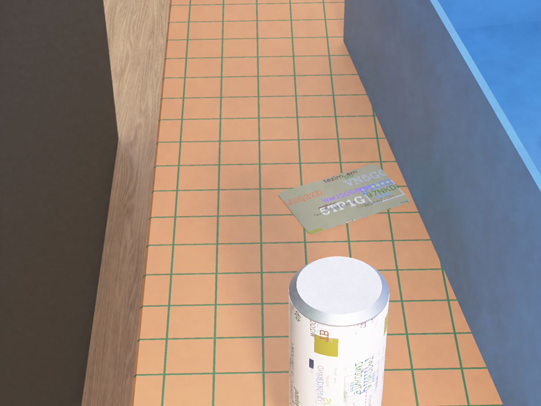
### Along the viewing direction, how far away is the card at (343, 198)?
89.9 centimetres.

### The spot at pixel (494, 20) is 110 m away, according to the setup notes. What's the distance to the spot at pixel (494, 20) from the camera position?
It looks closer to 108.8 centimetres, so I'd double-check that 110 m.

